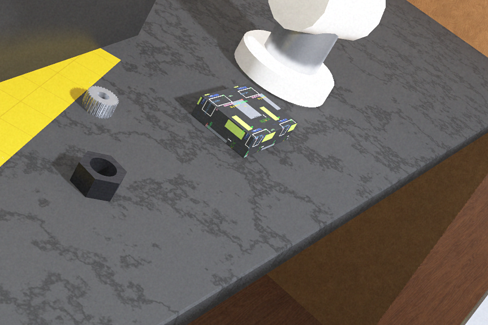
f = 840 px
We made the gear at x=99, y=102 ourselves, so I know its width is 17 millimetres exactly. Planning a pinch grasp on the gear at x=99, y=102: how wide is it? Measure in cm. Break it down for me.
Real size ≈ 1.7 cm (as stated)
Answer: 1.7 cm
